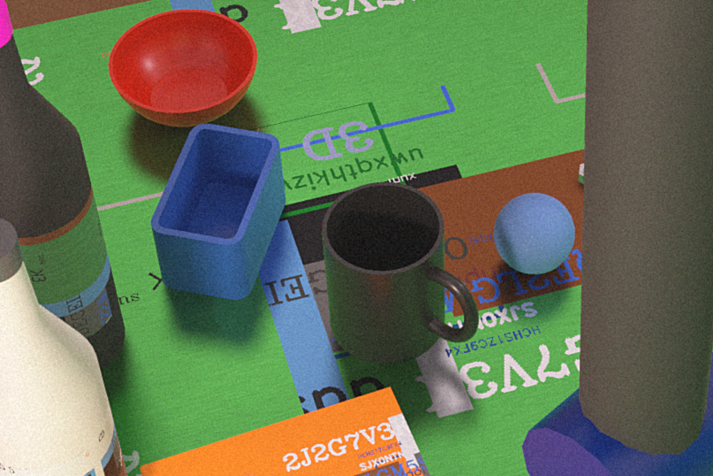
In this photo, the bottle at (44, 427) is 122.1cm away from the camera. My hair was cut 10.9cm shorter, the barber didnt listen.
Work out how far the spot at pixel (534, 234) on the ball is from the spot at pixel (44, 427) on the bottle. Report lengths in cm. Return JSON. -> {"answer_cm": 49.9}
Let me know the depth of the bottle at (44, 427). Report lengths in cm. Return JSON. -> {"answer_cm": 122.1}
